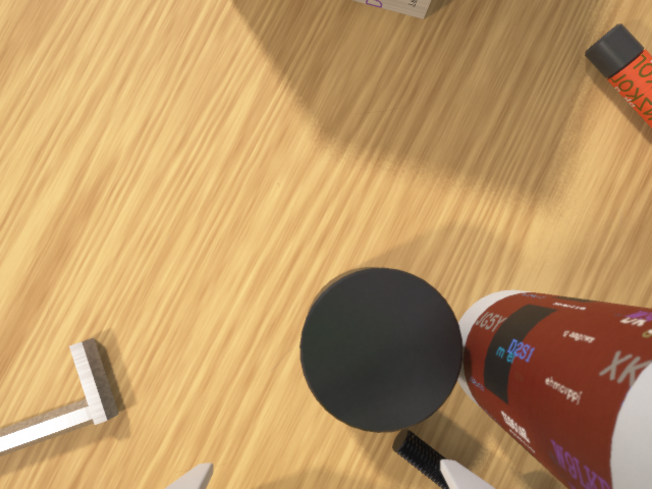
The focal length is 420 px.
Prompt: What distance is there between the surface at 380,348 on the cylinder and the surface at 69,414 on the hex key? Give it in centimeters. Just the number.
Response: 12.1

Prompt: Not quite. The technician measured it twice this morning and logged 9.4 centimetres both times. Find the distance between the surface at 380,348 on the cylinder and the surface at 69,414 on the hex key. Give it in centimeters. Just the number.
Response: 9.4

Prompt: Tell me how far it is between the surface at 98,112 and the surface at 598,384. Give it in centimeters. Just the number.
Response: 14.9

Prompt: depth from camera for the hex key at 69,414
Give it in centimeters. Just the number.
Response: 12.5

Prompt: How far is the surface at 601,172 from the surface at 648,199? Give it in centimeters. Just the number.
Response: 1.7

